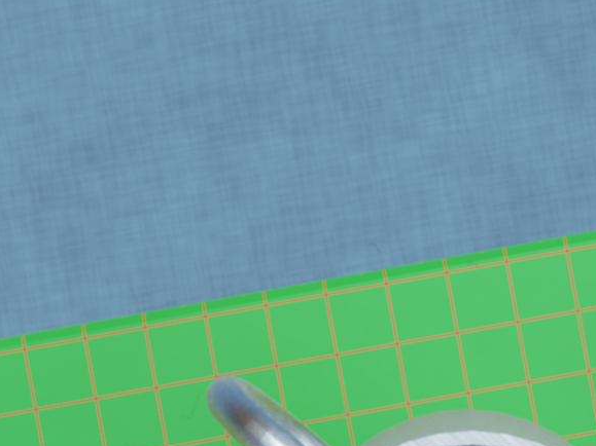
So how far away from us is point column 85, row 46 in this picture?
2.13 m
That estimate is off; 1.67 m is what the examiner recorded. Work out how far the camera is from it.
1.67 m
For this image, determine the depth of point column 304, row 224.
1.67 m
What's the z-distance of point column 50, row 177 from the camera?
1.67 m
